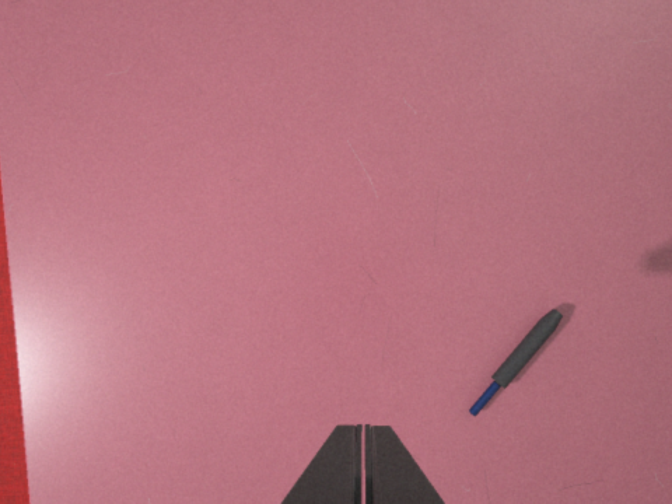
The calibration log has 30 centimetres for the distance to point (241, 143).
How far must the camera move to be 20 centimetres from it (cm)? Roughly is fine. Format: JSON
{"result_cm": 10}
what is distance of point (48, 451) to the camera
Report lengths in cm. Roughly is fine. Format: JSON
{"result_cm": 31}
